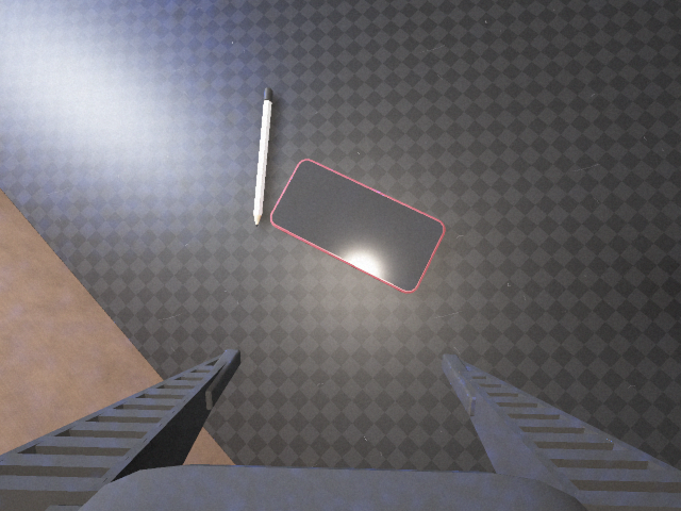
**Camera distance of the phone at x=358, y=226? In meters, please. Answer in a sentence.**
The range from the camera to the phone at x=358, y=226 is 0.239 metres.

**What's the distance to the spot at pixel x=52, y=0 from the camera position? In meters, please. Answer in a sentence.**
The camera is separated from the spot at pixel x=52, y=0 by 0.3 metres.

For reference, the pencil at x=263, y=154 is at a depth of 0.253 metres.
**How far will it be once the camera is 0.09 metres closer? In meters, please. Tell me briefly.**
It works out to 0.163 metres.

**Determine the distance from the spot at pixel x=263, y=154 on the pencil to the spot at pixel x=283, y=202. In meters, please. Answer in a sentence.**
The segment joining the spot at pixel x=263, y=154 on the pencil and the spot at pixel x=283, y=202 has a length of 0.05 metres.

